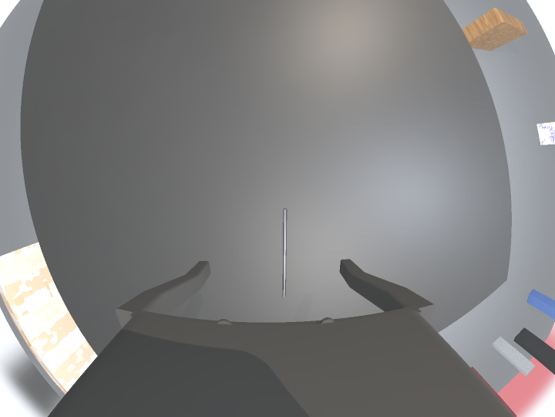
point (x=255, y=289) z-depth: 0.19 m
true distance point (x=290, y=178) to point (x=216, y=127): 0.07 m
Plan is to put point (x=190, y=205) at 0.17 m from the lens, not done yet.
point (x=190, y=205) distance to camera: 0.18 m
